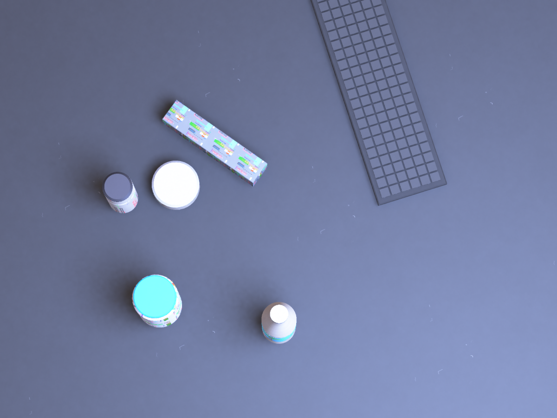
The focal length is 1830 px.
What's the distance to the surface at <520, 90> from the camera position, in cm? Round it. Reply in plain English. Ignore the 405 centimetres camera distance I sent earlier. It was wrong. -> About 334 centimetres from the camera.
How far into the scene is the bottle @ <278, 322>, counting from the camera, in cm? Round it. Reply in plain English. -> Somewhere near 304 centimetres.
